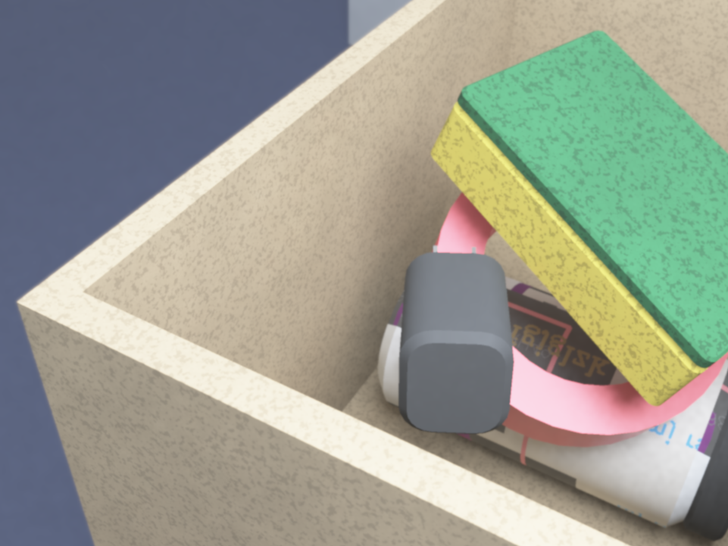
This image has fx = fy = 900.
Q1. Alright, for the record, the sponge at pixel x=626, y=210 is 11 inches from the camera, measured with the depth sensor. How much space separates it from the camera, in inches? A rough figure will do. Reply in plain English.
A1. The camera is 11 inches from the sponge at pixel x=626, y=210.

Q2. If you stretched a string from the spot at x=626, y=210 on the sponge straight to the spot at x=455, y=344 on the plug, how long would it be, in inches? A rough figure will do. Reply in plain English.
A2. I get 3 inches.

